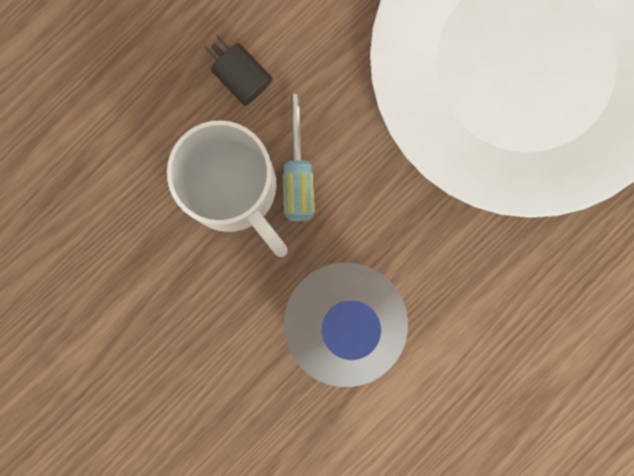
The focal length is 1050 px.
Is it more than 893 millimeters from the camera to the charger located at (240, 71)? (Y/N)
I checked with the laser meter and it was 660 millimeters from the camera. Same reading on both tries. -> N
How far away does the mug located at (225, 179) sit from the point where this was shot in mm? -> 674
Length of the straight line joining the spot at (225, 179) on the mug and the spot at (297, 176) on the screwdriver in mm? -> 49
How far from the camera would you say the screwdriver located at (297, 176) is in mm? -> 659
